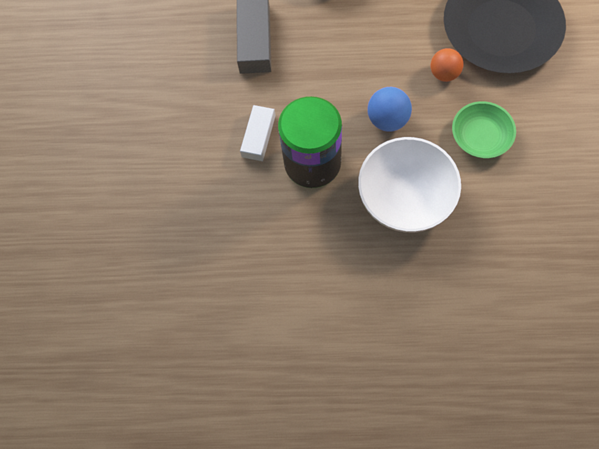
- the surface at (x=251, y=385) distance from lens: 81.3 cm
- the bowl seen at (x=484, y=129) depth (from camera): 90.6 cm
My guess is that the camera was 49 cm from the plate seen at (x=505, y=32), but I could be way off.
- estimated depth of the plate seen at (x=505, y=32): 95.5 cm
